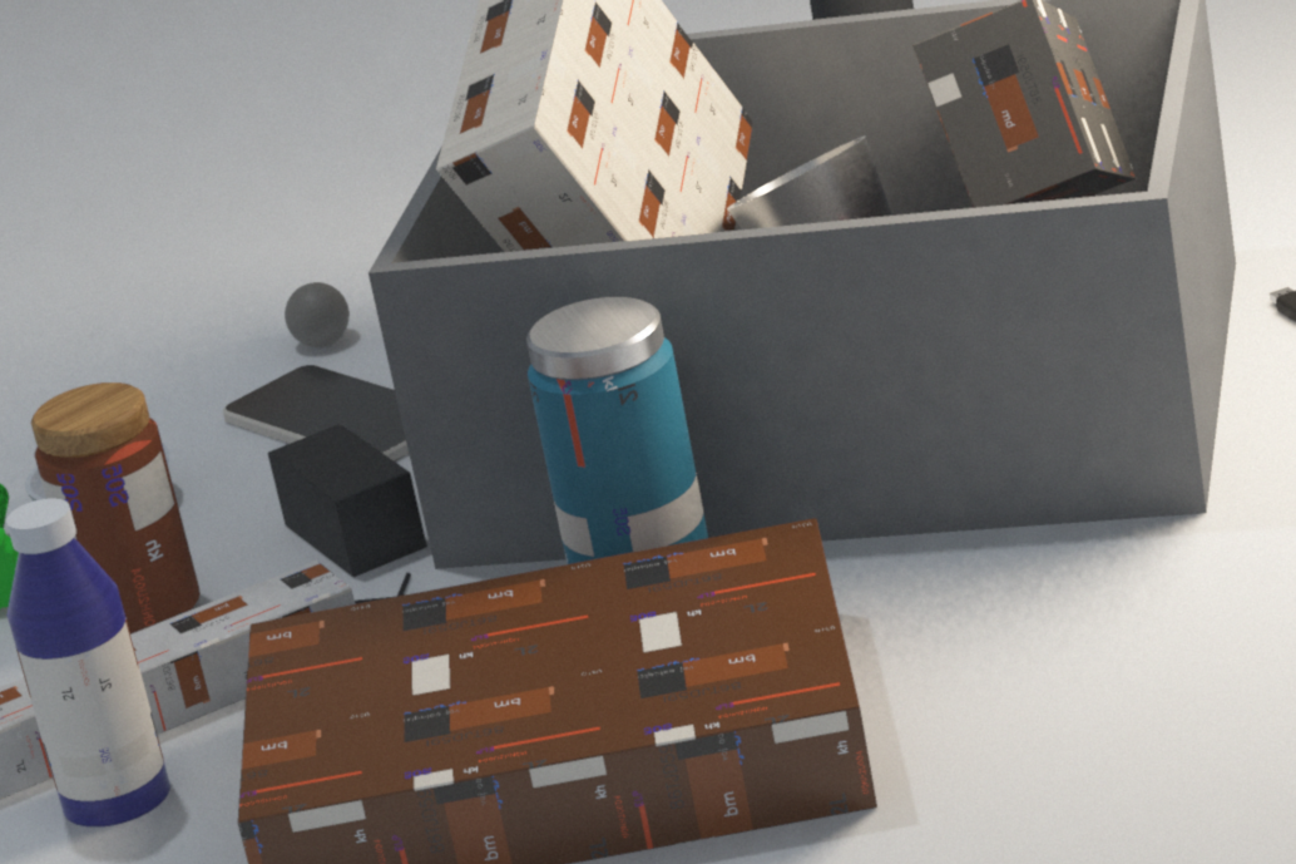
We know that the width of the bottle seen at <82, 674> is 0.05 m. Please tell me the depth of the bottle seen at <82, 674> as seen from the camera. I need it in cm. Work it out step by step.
Physical size: about 5.0 cm (from the question)
Edges: (24, 677), (134, 646)
Size in pixels = sqrt((134 - 24)^2 + (677 - 646)^2) = 114 px
Focal length: about 3880 px
Depth = focal length * physical size / size in pixels = 3880 * 5.0 / 114 = 170.2 cm
